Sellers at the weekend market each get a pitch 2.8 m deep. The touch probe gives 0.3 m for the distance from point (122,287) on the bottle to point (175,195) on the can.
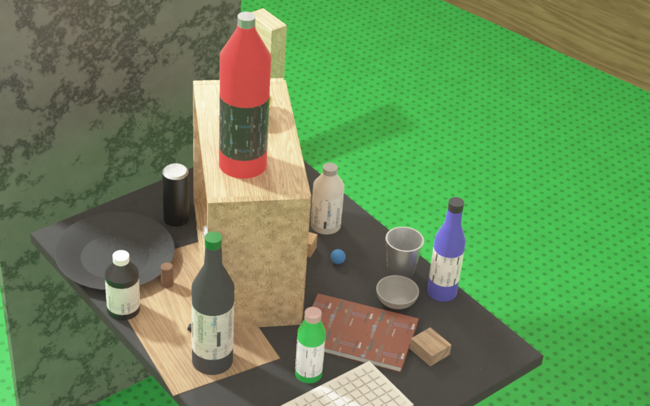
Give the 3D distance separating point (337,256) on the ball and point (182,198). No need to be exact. Roughly 0.4 m
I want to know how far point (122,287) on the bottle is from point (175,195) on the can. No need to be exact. 0.3 m
